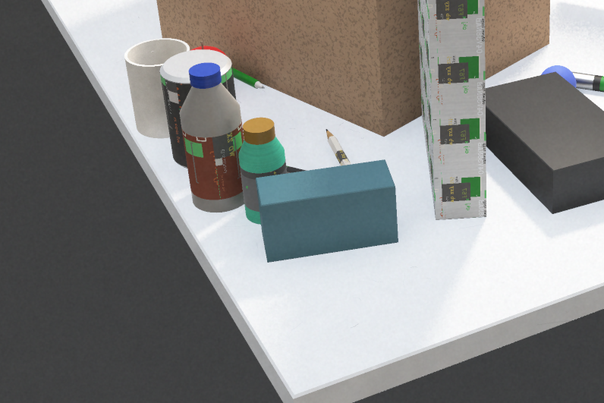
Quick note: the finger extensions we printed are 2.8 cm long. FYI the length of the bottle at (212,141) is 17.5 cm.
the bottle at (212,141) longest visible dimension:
17.5 cm
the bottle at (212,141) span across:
6.6 cm
